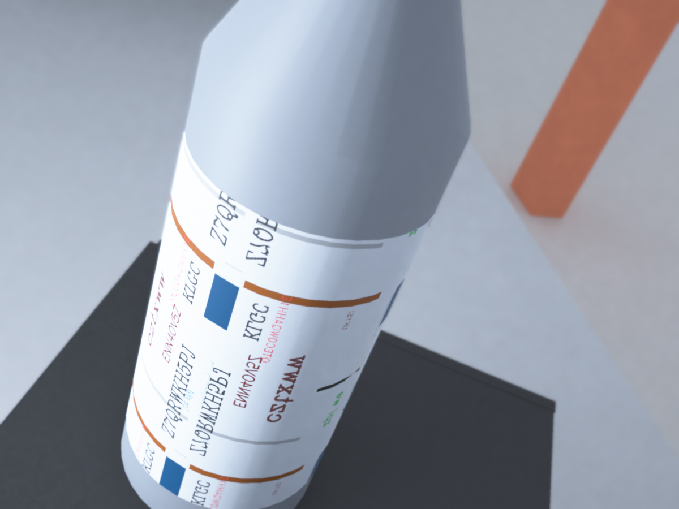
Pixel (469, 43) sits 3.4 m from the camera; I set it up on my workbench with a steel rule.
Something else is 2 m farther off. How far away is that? 5.4 m
